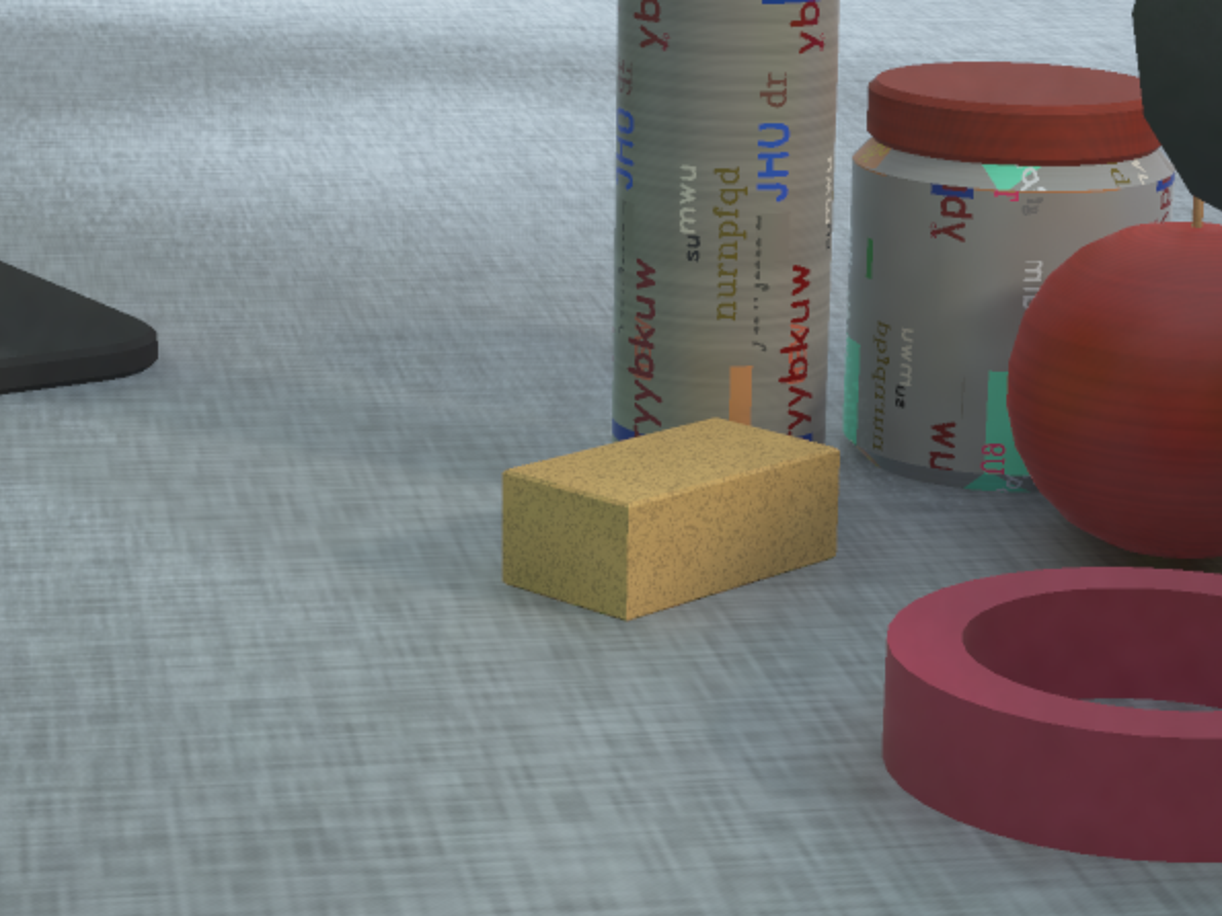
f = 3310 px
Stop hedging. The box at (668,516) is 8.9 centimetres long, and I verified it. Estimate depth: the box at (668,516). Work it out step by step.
Real span = 8.9 cm (as stated)
Opposite edges: (501, 561), (838, 477)
Apparent span = √((838 − 501)² + (561 − 477)²) = 347 px
Depth = focal length × real span / apparent span = 3310 × 8.9 / 347 = 84.9 cm
